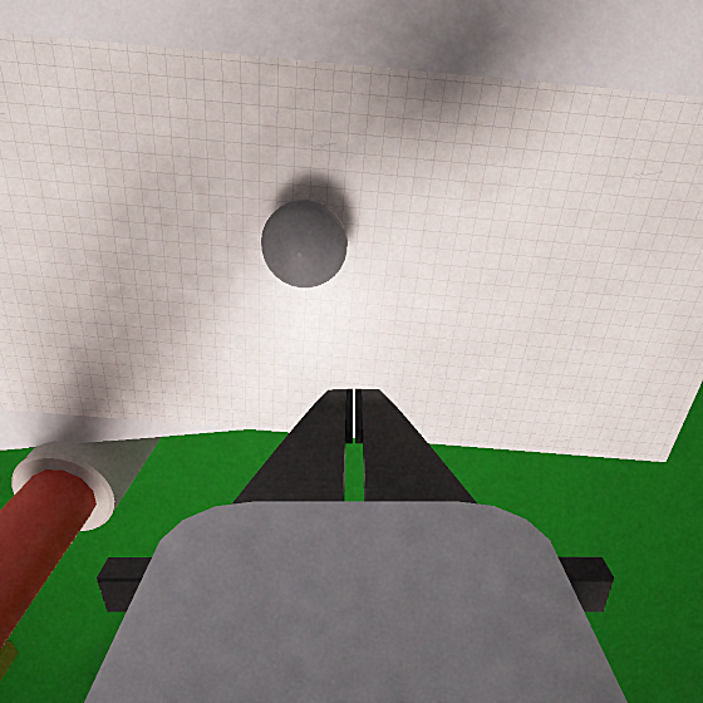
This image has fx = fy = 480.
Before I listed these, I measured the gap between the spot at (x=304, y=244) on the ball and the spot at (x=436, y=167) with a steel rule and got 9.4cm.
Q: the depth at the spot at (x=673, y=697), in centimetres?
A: Roughly 163 cm
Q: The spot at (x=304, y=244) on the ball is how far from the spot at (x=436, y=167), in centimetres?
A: 9.4 cm
